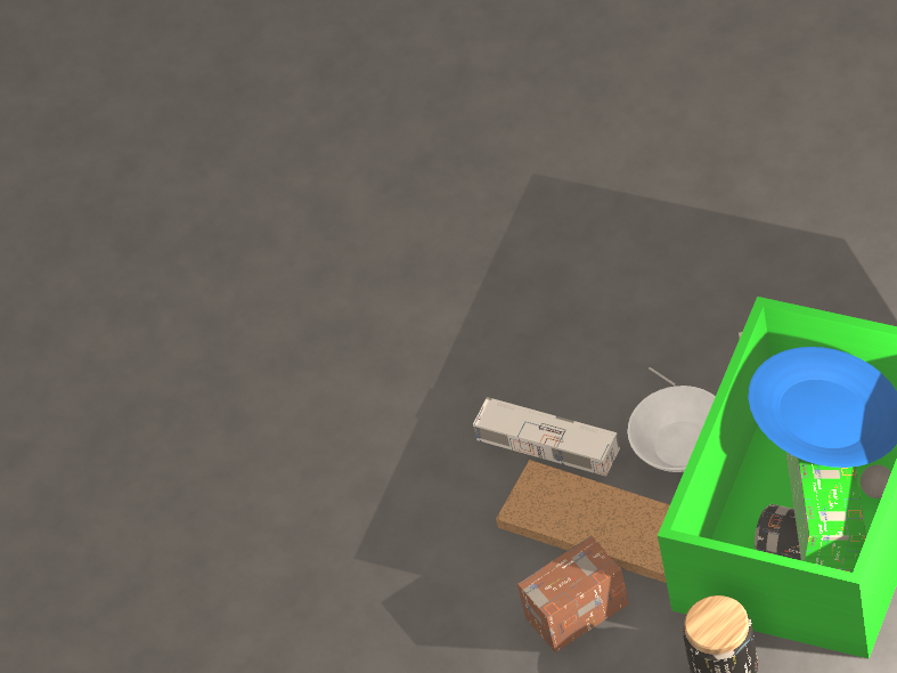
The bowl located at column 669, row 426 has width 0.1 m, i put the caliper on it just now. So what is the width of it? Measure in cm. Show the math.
Actual size = 10.0 cm (from the question)
There's nothing to calculate: the width is 10.0 cm.
